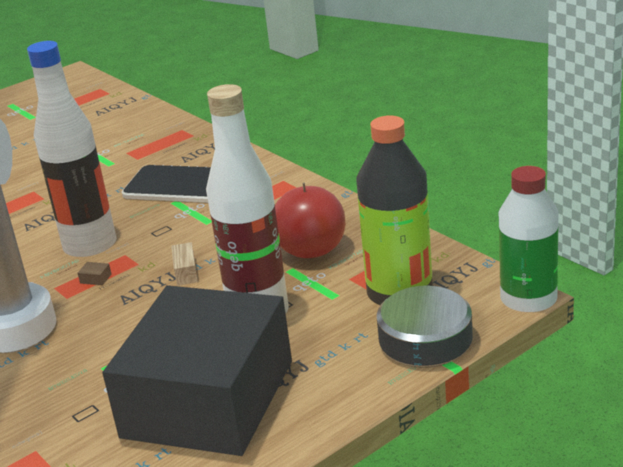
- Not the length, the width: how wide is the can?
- 8.3 cm.
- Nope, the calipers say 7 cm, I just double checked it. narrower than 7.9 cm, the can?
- Yes.
